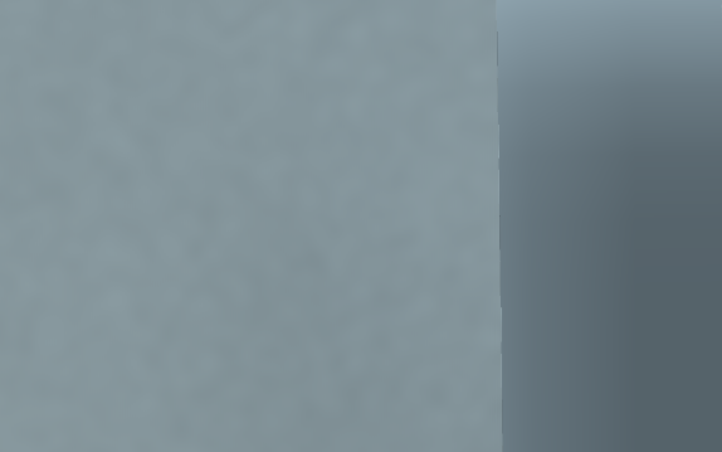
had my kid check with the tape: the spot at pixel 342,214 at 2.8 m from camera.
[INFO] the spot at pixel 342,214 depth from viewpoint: 2.8 m
